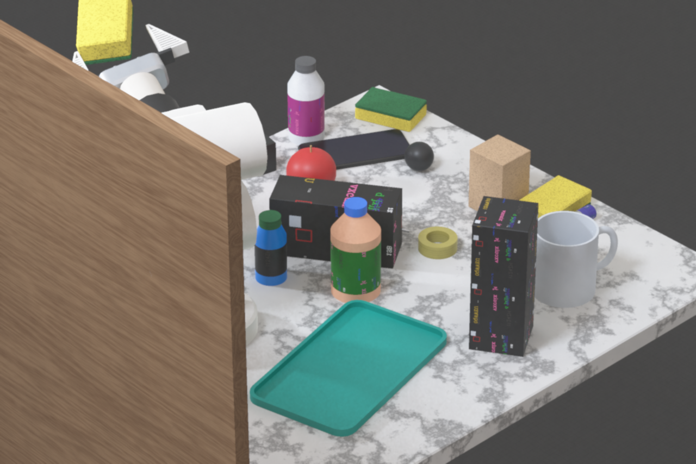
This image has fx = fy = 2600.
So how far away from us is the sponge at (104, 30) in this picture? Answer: 11.6 feet.
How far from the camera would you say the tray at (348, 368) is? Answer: 10.9 feet.
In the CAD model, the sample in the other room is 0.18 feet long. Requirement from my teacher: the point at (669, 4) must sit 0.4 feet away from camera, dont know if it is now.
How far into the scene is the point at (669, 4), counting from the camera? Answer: 19.6 feet.
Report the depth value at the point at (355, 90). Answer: 18.5 feet.
